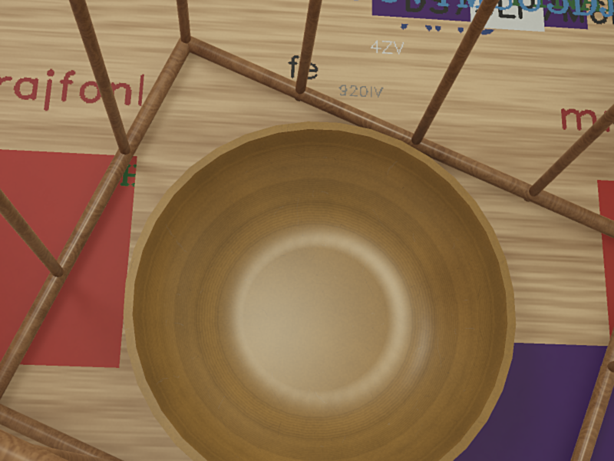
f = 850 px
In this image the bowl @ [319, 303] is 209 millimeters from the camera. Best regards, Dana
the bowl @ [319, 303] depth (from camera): 209 millimeters
